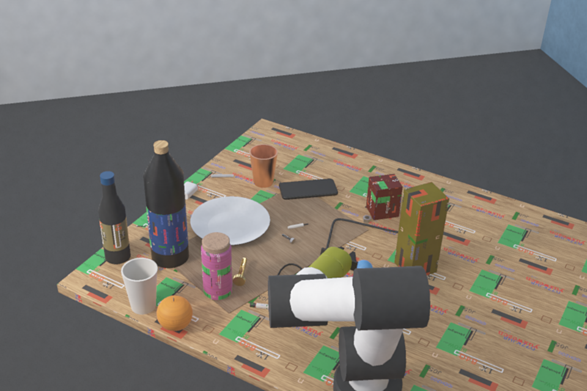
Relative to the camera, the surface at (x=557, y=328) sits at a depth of 1.71 m.
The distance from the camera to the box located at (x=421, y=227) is 1.74 m.
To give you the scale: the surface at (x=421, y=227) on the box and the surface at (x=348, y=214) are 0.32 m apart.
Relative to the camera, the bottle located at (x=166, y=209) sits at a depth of 1.75 m.
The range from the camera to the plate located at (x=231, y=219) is 2 m.
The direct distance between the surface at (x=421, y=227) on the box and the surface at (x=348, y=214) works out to 0.32 m.
